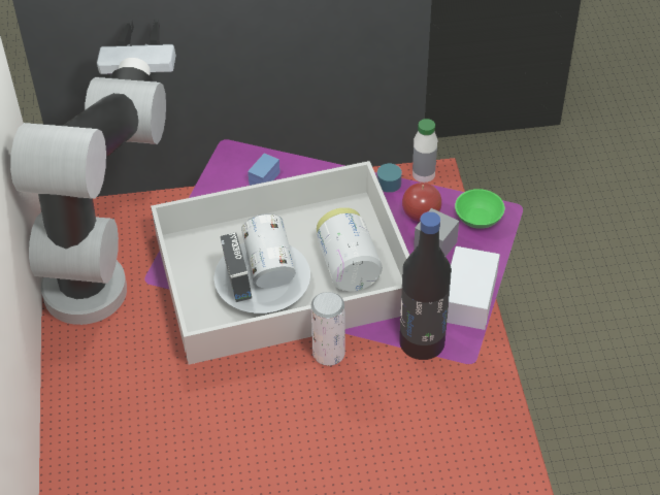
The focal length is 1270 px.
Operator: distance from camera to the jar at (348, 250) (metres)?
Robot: about 2.13 m
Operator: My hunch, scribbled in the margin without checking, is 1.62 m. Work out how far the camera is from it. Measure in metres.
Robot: about 2.13 m
